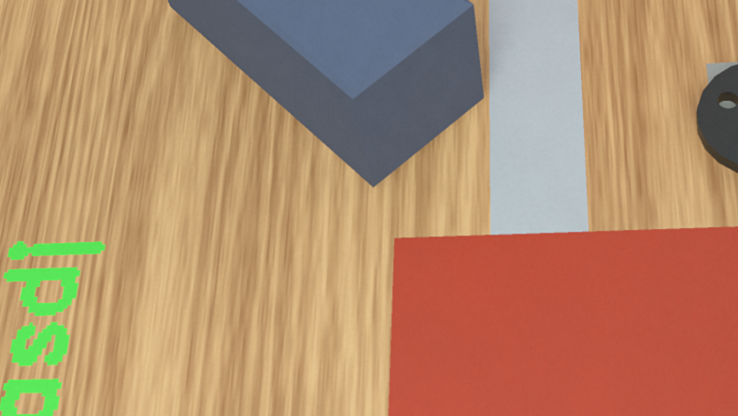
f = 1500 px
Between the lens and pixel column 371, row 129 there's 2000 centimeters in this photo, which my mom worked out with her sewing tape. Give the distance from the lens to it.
2000 centimeters can't be right. It looks like about 28.2 centimeters.
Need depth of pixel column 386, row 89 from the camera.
27.7 centimeters
